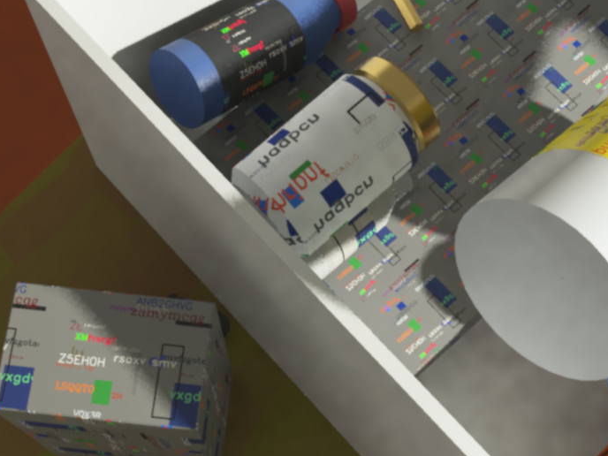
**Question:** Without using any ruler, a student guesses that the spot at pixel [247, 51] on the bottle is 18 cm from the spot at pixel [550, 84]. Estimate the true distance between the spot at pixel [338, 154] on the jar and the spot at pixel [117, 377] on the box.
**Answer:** Around 15.6 cm, point to point.

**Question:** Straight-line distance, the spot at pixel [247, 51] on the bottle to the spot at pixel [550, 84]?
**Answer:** Straight line: 19.9 cm.

